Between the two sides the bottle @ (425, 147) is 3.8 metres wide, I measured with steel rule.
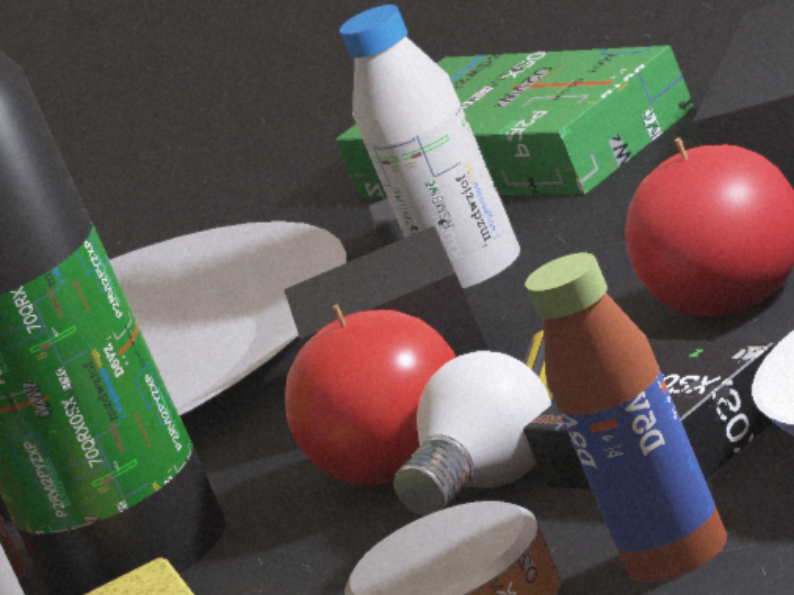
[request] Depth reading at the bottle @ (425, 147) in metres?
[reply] 2.2 metres
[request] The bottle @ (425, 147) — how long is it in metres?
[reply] 0.14 metres
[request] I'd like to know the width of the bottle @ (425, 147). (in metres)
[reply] I think there's been a mix-up: it looks like 0.05 metres, not 3.8 metres.
